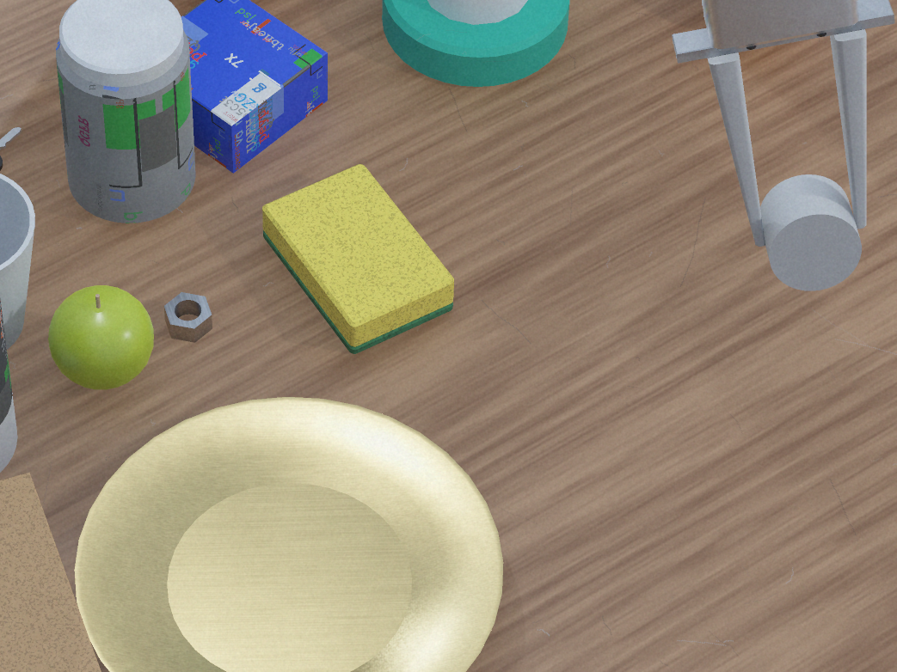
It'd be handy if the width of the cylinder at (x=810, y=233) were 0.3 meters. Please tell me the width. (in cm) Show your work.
Distance: about 155.1 cm
Edge pixels: (766, 243), (854, 221)
Size in the image = sqrt((854 - 766)^2 + (243 - 221)^2) = 91 px
Focal length: about 3110 px
Actual size = distance * size in the image / focal length = 155.1 * 91 / 3110 = 4.5 cm
